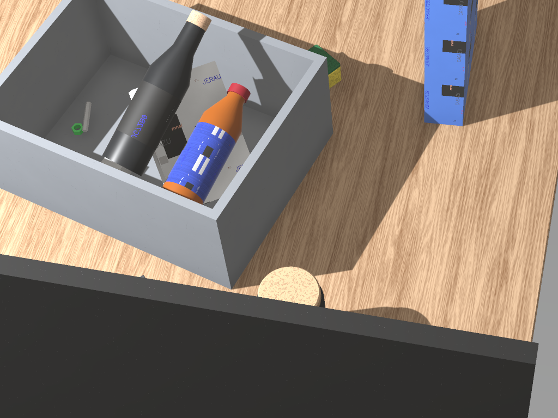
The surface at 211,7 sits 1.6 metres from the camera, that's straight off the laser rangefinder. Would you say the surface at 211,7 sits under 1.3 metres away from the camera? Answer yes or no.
no
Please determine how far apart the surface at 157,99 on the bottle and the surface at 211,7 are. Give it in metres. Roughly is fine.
approx. 0.3 metres
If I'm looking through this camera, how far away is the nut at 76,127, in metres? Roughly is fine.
approx. 1.5 metres
